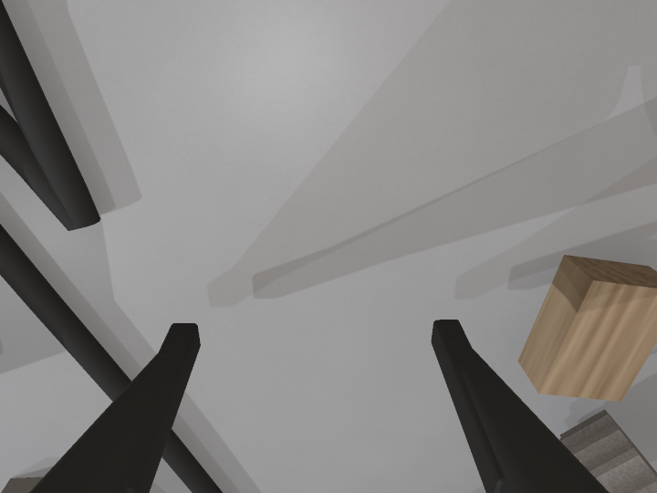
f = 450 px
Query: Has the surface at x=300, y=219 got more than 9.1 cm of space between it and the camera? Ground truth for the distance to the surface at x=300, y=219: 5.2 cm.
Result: No.
